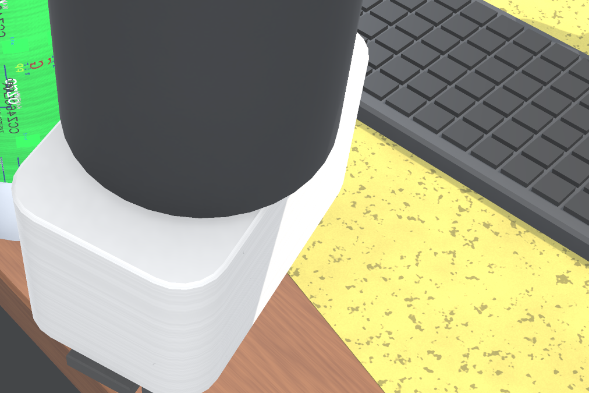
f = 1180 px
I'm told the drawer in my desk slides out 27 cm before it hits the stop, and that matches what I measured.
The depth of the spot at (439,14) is 70 cm.
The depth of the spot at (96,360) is 32.1 cm.
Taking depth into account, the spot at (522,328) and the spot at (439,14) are 22.3 cm apart.
